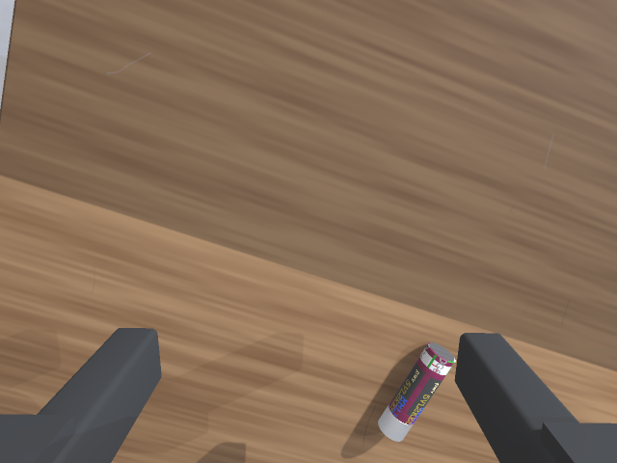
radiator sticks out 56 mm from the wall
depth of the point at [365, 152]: 170 mm
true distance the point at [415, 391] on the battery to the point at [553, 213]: 102 mm
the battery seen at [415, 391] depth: 190 mm
